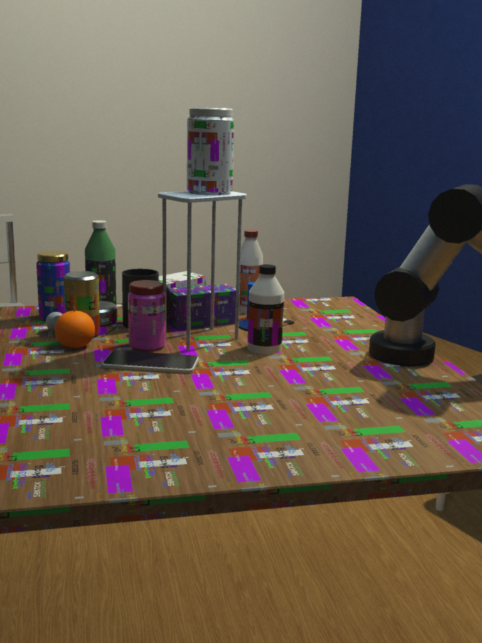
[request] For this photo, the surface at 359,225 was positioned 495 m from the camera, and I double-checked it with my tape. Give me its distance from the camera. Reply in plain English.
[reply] Roughly 495 cm. The 495 m figure must have the wrong number or unit.
